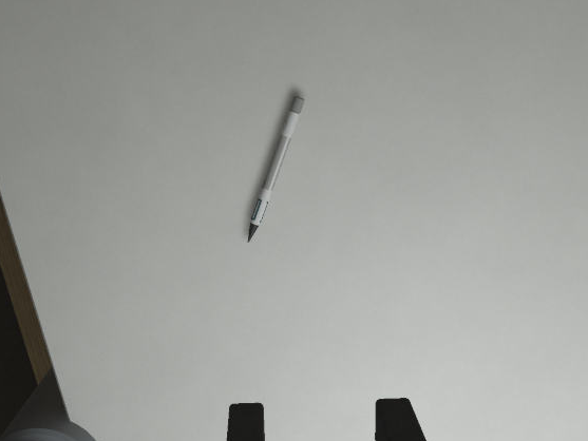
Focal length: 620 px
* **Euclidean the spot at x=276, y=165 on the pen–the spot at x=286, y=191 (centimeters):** 2.3
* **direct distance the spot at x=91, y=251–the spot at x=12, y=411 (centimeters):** 71.8
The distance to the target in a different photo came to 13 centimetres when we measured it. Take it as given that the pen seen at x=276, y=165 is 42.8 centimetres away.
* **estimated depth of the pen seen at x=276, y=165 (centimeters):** 42.8
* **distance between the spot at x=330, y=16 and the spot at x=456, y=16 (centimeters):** 8.4
